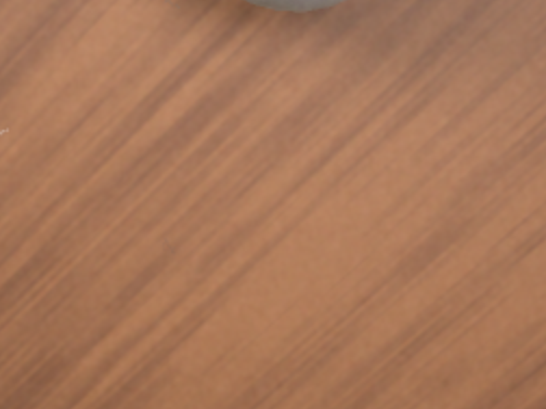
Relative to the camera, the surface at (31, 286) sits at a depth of 28 cm.
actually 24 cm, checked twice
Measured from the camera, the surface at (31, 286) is 24 cm away.
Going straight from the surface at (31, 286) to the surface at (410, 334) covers 11 cm.
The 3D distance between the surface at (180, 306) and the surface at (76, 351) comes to 3 cm.
